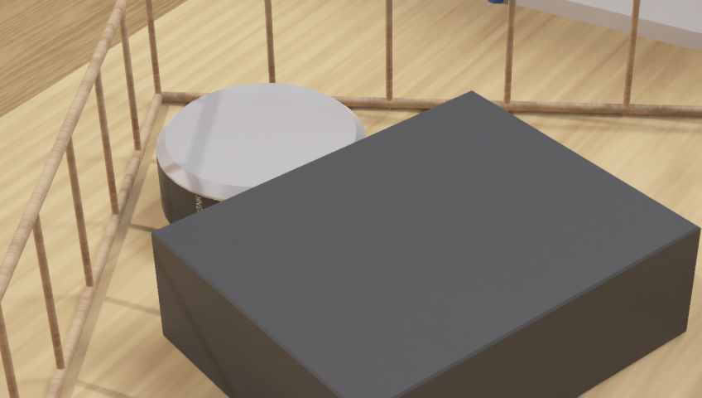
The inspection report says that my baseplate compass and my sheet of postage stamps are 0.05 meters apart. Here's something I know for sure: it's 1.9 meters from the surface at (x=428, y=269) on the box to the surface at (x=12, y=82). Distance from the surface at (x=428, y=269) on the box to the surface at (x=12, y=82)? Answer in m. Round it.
1.9 meters

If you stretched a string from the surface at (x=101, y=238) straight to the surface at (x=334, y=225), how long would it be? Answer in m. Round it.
0.12 meters

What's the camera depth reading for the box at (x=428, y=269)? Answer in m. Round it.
0.51 meters

